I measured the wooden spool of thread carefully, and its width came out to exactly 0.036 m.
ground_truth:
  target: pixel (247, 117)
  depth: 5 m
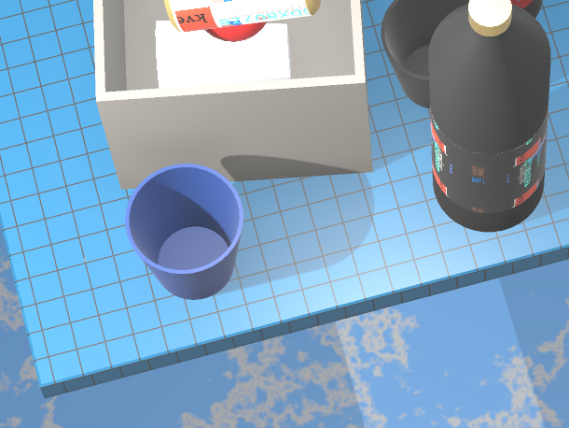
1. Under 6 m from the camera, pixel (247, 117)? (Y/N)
Y
